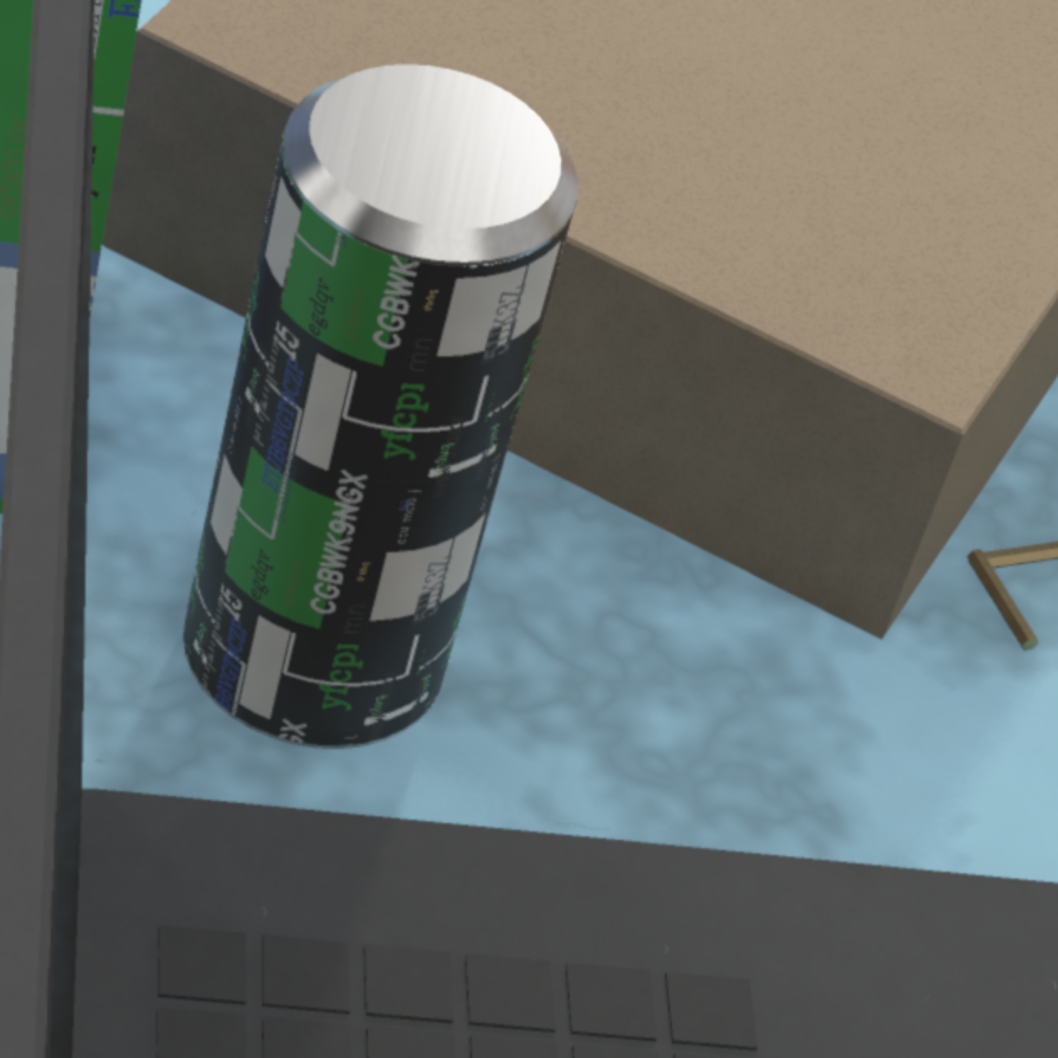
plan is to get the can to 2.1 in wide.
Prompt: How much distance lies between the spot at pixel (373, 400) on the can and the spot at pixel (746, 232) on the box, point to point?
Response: 5.5 in.

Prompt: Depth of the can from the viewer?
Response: 26.2 in.

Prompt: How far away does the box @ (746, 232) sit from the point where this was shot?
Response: 30.5 in.

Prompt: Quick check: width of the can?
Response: 2 in.

